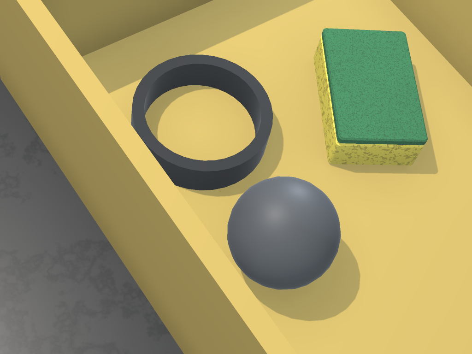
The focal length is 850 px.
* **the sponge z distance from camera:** 561 millimetres
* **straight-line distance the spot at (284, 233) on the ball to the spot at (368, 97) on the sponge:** 140 millimetres
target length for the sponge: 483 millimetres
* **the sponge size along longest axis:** 97 millimetres
